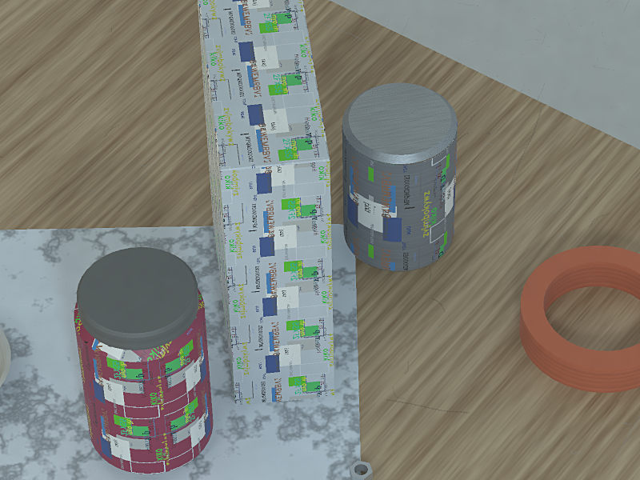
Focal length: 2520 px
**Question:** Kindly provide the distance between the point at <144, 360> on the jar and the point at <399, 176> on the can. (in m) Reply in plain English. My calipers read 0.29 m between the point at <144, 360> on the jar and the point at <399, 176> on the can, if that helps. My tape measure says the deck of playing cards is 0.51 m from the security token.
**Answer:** 0.29 m

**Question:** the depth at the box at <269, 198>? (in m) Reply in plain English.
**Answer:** The depth is 1.87 m.

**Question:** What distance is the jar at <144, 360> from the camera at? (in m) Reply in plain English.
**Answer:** That's 1.89 m.

